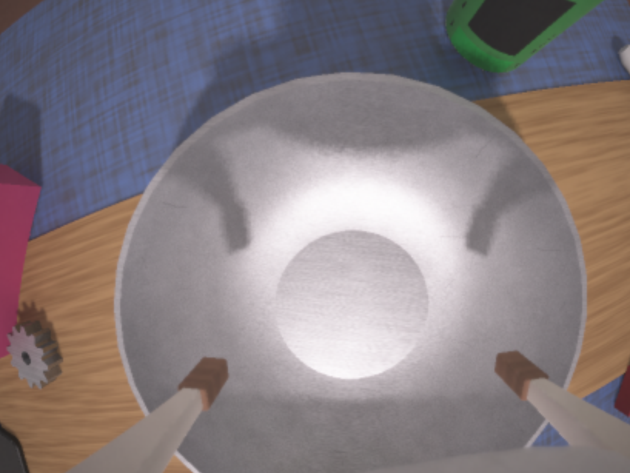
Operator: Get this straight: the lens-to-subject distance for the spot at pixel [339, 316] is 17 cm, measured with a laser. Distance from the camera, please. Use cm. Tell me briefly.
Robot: The depth of the spot at pixel [339, 316] is 17 cm.
